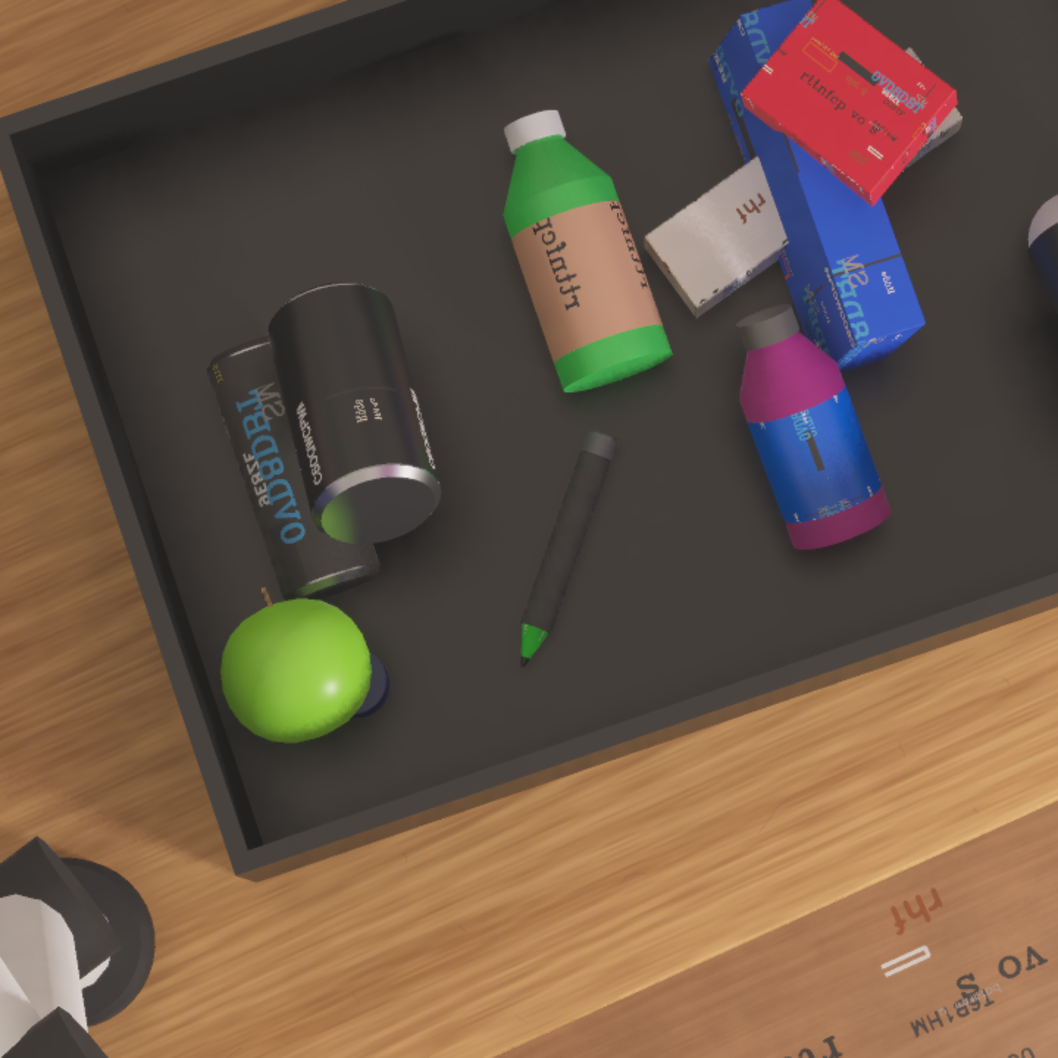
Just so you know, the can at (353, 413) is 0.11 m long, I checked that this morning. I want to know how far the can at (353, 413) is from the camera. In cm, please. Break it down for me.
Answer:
Actual size ≈ 11.0 cm, as given
Endpoints: (322, 286), (385, 539)
Size in the image = √((385 − 322)² + (539 − 286)²) = 261 px
Focal length ≈ 4370 px
Distance from the camera = focal length × actual size ÷ size in the image = 4370 × 11.0 ÷ 261 = 184.2 cm
